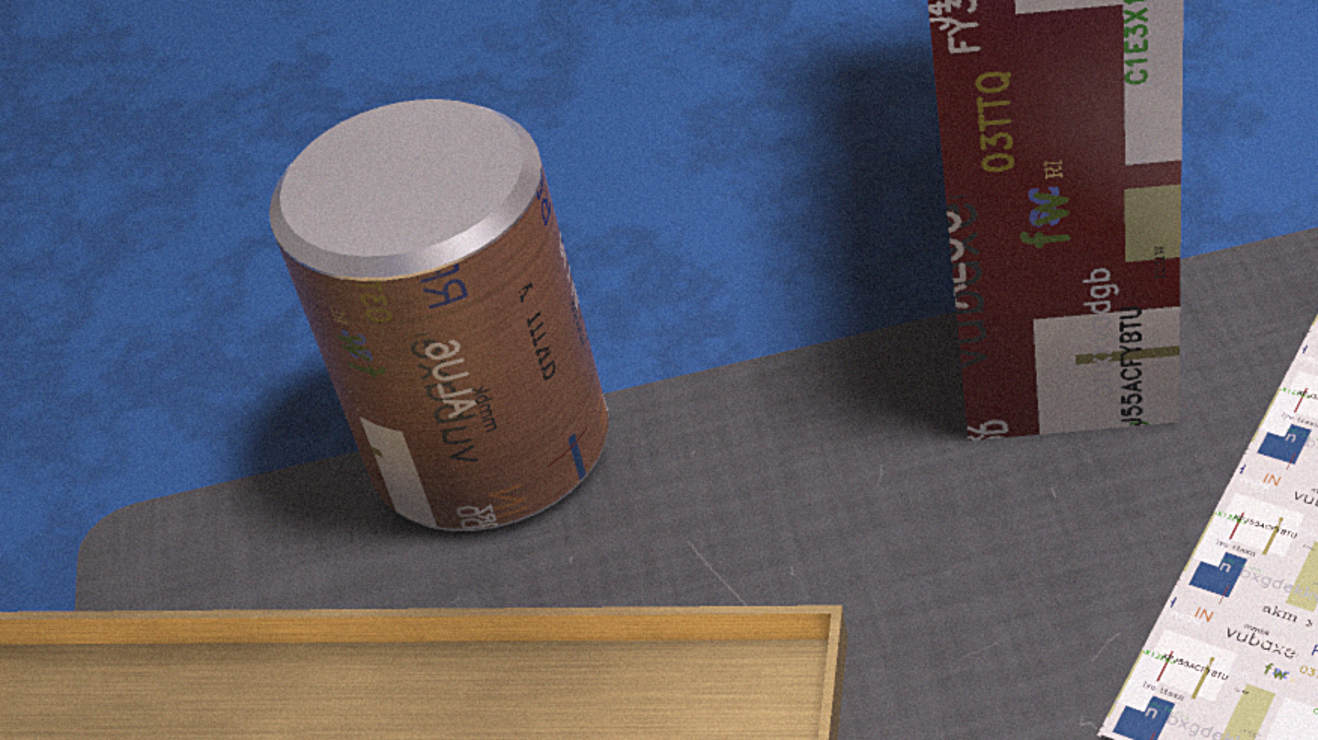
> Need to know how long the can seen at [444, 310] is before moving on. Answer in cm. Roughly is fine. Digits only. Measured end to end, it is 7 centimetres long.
7
